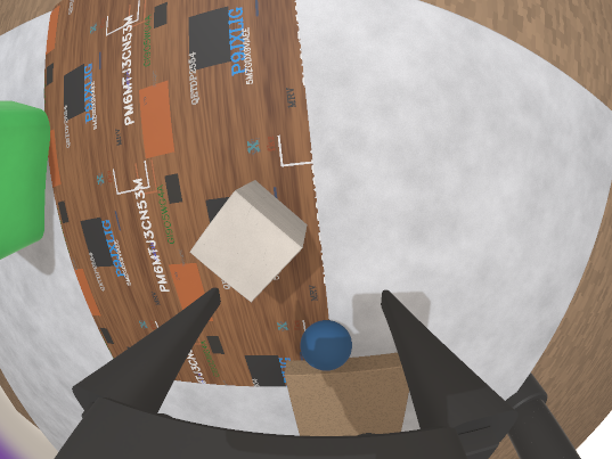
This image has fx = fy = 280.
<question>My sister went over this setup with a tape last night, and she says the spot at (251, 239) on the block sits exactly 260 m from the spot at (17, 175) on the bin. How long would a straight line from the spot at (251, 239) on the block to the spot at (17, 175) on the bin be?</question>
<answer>260 m can't be right. It looks like about 260 millimetres.</answer>
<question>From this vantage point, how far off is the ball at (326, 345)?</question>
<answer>199 millimetres</answer>
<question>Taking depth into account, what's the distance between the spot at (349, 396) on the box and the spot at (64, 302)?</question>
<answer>358 millimetres</answer>
